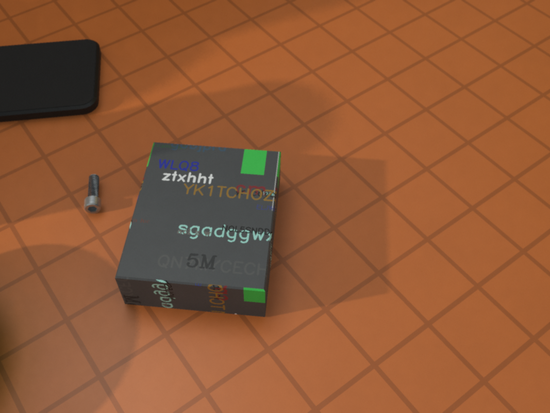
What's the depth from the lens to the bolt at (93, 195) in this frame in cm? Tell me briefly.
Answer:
Somewhere near 33.5 cm.
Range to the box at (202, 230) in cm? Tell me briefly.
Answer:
About 30 cm.
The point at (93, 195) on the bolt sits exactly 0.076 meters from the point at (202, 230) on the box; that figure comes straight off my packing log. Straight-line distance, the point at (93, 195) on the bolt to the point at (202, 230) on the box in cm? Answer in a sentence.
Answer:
I get 7.6 cm.
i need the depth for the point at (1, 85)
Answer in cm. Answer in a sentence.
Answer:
The depth is 38.6 cm.
